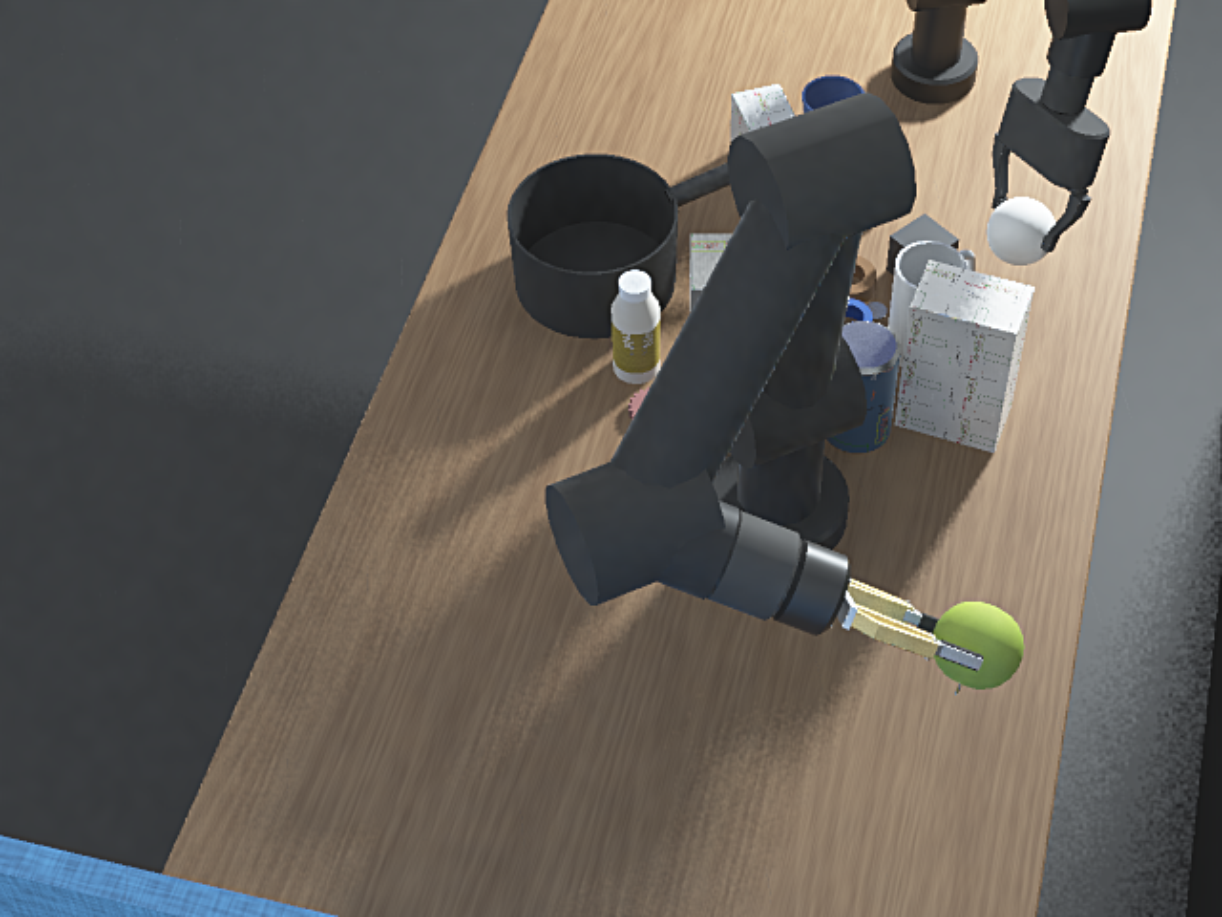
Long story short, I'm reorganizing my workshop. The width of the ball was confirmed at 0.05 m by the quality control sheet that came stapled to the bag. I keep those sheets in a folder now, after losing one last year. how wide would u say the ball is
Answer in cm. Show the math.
Real size = 5.0 cm (from the question)
There's nothing to calculate: the width is 5.0 cm.
